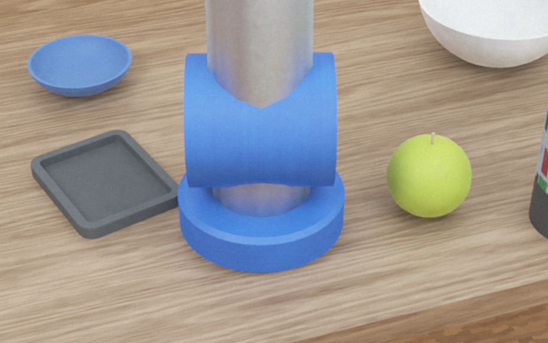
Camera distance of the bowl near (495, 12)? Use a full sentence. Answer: The z-distance from the camera to the bowl near (495, 12) is 113.7 cm.
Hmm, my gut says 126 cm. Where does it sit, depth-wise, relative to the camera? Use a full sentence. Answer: Measured from the camera, the bowl near (495, 12) is 113.7 cm away.
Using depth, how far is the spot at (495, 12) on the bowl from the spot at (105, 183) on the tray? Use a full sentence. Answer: Between the spot at (495, 12) on the bowl and the spot at (105, 183) on the tray, the distance is 45.8 cm.
